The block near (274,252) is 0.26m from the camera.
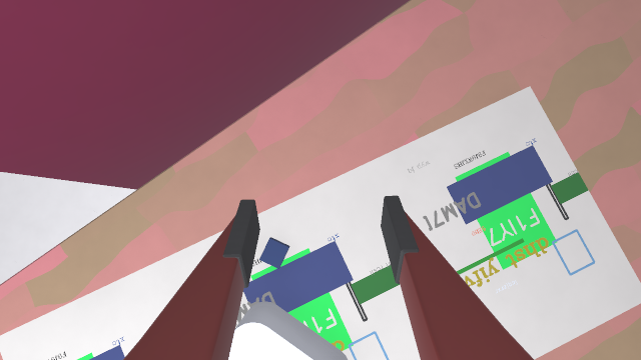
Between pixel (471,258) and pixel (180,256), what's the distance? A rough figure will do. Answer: 0.25m
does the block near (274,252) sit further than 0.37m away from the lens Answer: no
